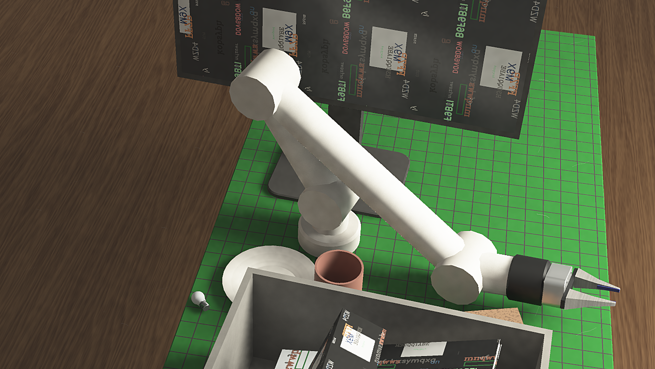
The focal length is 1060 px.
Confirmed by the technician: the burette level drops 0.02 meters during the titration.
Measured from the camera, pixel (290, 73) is 1.54 meters away.
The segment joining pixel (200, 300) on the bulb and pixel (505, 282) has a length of 0.44 meters.
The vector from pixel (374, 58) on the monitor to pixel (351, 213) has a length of 0.25 meters.
